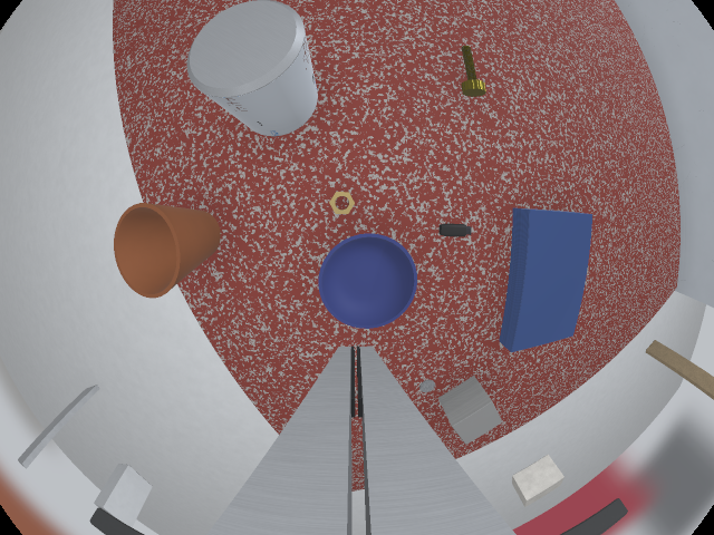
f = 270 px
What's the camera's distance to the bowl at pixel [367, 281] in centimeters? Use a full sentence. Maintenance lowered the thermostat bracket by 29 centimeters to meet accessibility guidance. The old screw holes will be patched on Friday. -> In camera coordinates, the bowl at pixel [367, 281] has a depth of 25.1 centimeters.
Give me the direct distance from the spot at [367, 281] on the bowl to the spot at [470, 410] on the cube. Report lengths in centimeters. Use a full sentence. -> The distance from the spot at [367, 281] on the bowl to the spot at [470, 410] on the cube is 18.8 centimeters.
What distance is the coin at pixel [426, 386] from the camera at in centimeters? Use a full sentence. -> The coin at pixel [426, 386] sits 28.9 centimeters from the camera.
